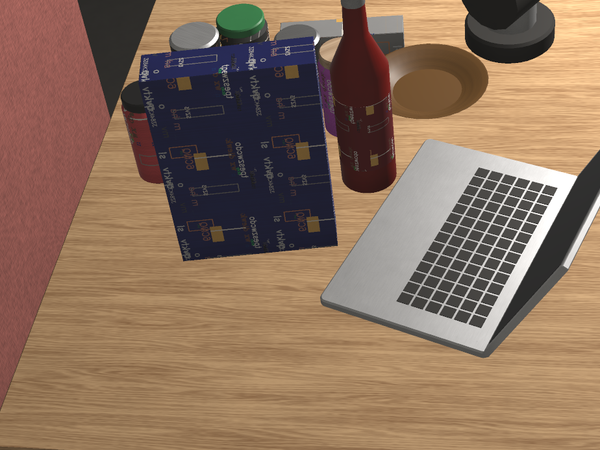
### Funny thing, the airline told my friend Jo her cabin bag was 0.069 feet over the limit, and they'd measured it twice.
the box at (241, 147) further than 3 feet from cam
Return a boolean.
true

